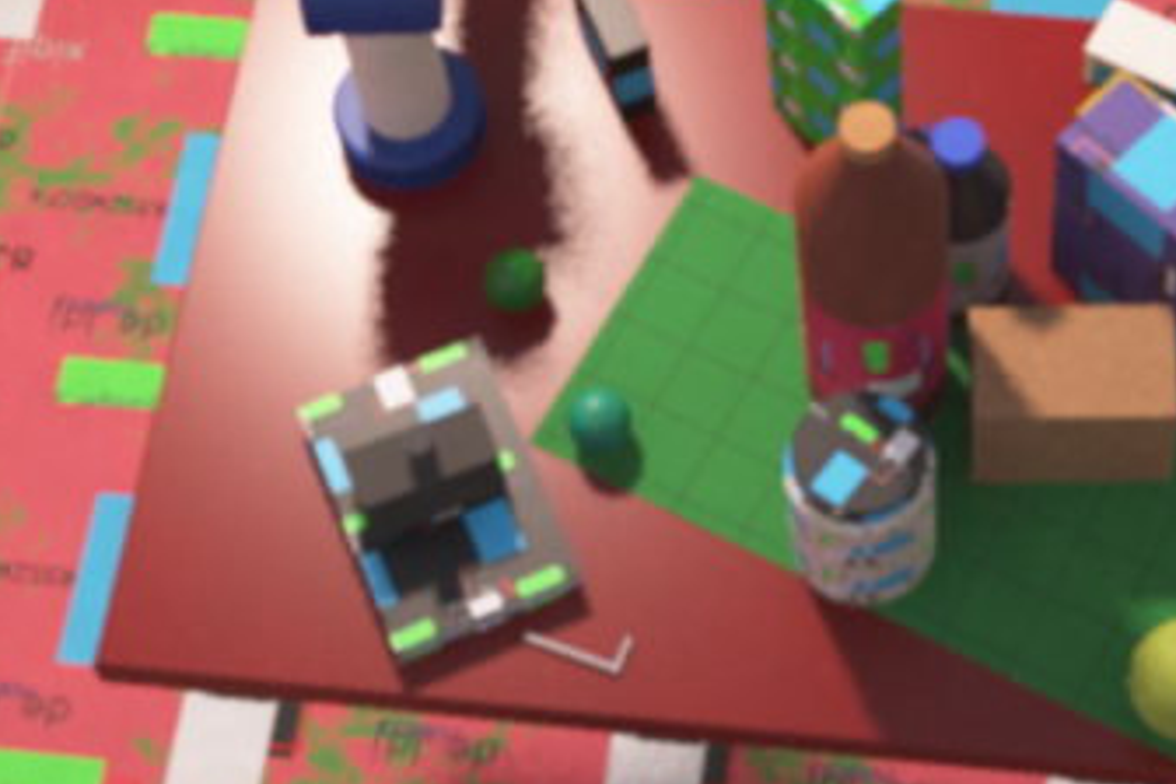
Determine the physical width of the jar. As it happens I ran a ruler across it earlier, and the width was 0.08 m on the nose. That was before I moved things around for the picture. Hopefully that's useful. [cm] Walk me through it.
True size ≈ 8.0 cm (given)
So the width is 8.0 cm.
